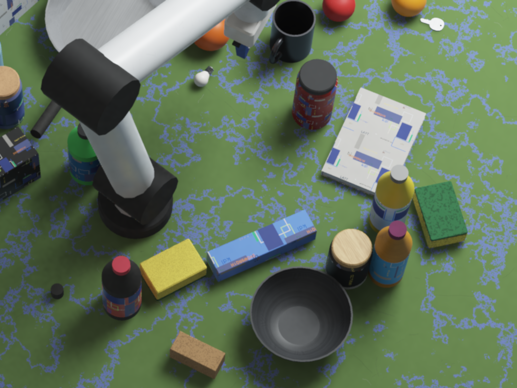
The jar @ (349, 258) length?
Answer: ~0.11 m
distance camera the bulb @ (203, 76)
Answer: ~3.54 m
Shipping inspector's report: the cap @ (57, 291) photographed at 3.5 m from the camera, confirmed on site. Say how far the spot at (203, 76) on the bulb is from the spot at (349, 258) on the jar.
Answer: ~0.49 m
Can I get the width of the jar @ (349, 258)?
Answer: ~0.08 m
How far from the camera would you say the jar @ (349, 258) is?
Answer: ~3.44 m
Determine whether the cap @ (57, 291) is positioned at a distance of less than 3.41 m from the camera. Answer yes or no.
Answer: no
